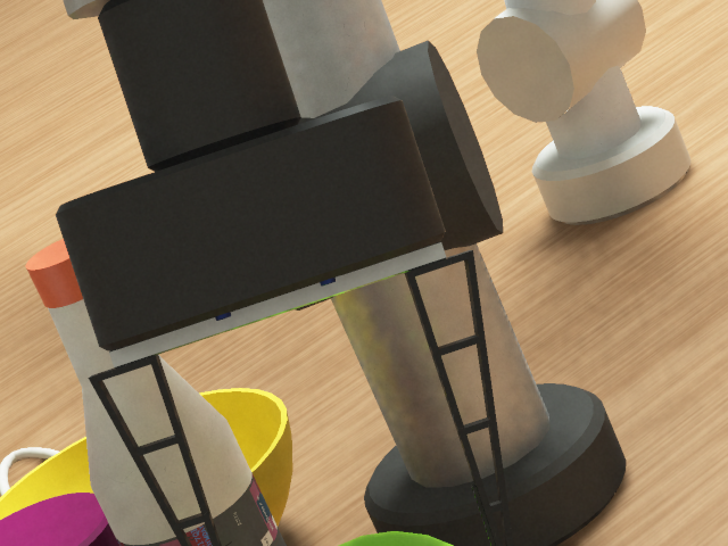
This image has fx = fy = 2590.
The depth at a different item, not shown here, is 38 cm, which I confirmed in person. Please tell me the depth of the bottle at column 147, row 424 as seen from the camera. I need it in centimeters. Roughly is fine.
100 cm.

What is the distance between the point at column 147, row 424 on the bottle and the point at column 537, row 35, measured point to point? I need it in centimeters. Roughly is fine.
51 cm.

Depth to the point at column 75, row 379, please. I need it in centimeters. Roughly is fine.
160 cm.

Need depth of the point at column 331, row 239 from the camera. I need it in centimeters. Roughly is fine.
79 cm.

